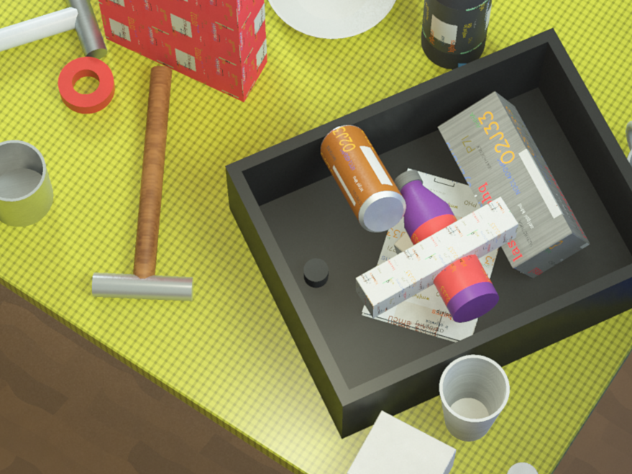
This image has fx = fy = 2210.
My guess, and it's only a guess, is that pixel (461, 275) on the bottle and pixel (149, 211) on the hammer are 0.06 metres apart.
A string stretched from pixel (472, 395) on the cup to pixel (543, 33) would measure 0.41 metres.
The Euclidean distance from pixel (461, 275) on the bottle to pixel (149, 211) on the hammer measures 0.37 metres.
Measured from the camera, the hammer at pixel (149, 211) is 2.48 metres away.
